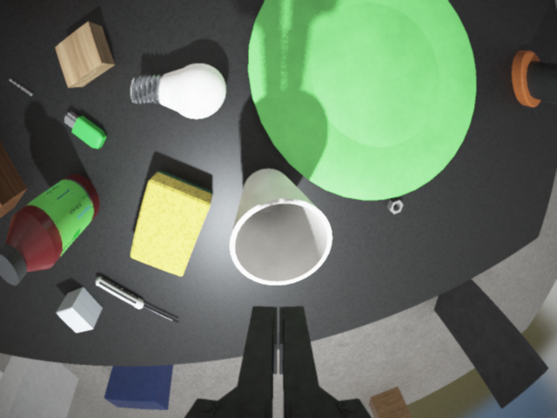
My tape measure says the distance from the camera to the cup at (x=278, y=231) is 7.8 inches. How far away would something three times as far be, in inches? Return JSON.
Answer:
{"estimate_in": 23.4}
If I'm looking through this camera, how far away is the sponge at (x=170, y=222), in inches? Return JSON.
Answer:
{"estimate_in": 7.4}
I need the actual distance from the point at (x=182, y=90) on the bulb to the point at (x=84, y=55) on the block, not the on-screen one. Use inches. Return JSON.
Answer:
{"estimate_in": 3.6}
